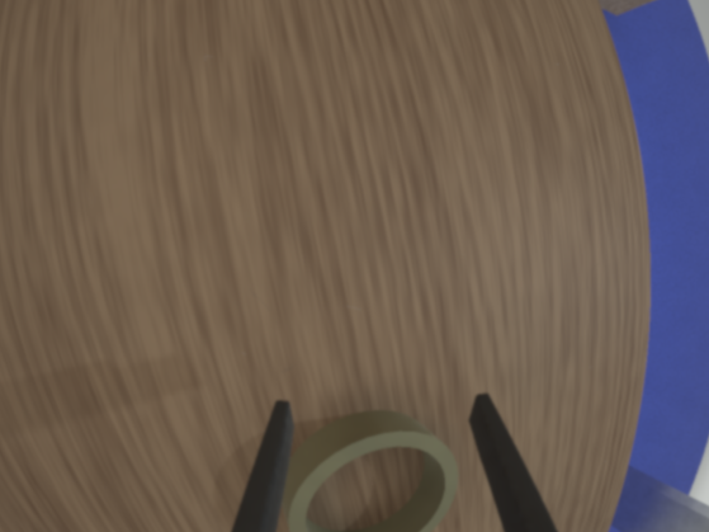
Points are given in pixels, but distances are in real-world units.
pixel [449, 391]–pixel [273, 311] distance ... 10.7 cm
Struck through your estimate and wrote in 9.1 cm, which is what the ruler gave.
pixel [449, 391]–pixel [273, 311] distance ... 9.1 cm
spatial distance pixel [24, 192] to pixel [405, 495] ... 21.7 cm
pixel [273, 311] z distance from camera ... 13.5 cm
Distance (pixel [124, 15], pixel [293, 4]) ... 7 cm
